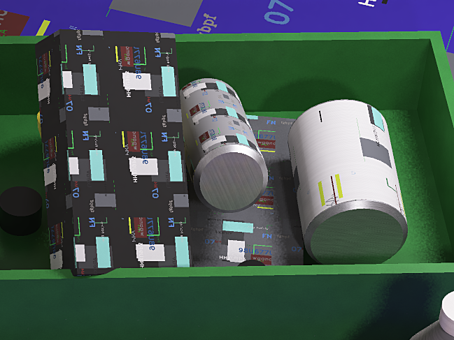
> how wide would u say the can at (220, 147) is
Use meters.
0.05 m.
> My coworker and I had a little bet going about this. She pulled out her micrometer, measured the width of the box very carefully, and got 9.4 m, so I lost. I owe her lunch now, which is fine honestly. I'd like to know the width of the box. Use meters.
I think there's been a mix-up: it looks like 0.1 m, not 9.4 m.
